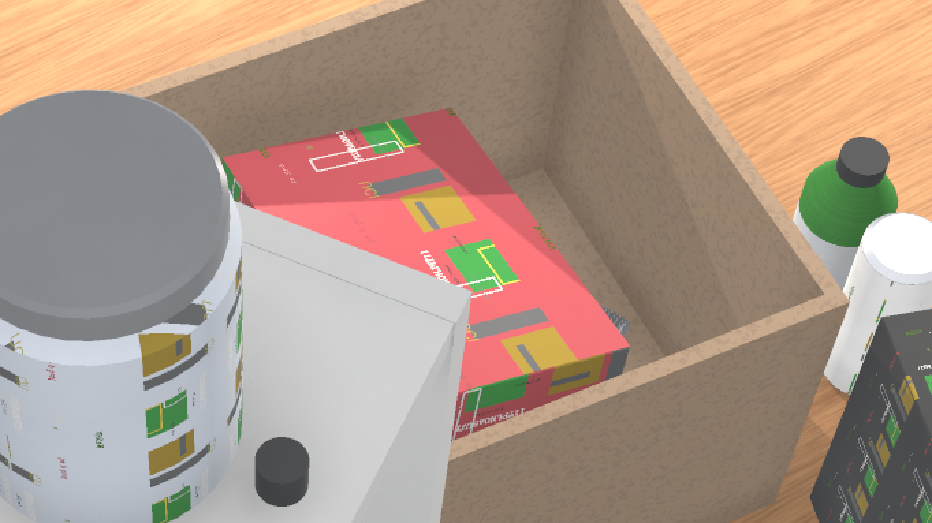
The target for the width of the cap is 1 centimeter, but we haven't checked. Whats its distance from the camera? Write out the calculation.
Actual size ~ 1.7 cm
Edge pixels: (254, 471), (308, 471)
Size in the image = 308 - 254 = 54 px
Focal length ~ 2430 px
Distance from the camera = focal length * actual size / size in the image = 2430 * 1.7 / 54 = 76.5 cm
